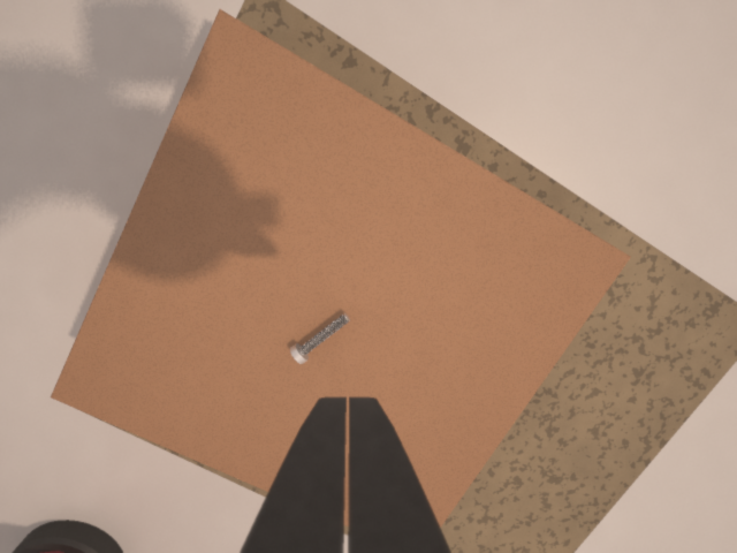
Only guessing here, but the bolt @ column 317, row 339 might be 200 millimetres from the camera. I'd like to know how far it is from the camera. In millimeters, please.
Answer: 251
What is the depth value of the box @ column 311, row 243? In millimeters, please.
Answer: 245
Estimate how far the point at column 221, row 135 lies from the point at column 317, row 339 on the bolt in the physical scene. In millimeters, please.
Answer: 119
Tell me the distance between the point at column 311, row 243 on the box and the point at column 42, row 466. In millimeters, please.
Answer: 309
